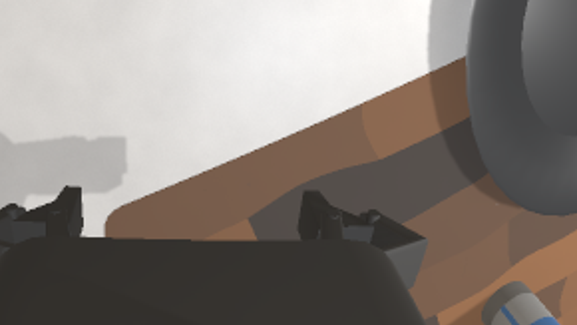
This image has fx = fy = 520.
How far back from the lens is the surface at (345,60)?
259 millimetres
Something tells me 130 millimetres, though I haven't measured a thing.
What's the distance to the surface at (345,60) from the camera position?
259 millimetres
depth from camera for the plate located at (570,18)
282 millimetres
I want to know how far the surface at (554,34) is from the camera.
283 millimetres
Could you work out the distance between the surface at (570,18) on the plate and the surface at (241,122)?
212 millimetres
